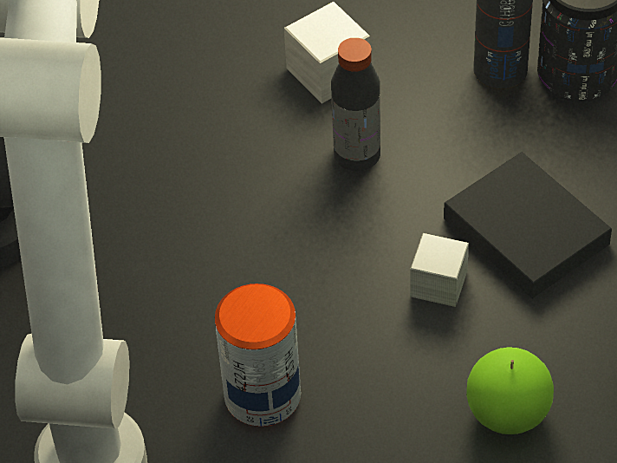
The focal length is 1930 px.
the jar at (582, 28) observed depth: 1.8 metres
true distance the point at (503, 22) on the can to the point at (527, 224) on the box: 0.2 metres
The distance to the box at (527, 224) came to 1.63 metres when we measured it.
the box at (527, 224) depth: 1.63 metres
